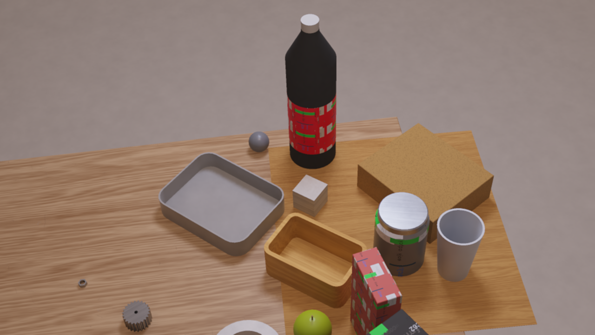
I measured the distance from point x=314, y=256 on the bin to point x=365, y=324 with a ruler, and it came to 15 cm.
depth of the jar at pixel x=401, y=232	91 cm.
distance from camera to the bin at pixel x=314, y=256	99.4 cm.
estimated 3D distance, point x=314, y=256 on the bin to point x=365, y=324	15 cm.
